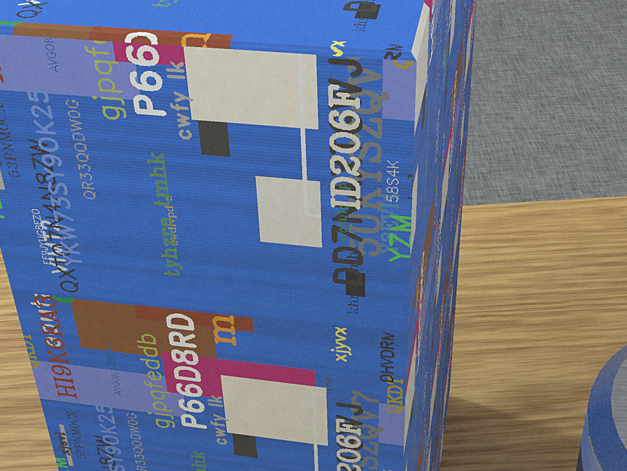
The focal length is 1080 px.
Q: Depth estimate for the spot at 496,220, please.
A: 46.7 cm or so.
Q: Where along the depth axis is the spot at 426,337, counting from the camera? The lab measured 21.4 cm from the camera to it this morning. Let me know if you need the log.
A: It's 21.4 cm, as stated.
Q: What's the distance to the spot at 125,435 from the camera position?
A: That's 19.1 cm.
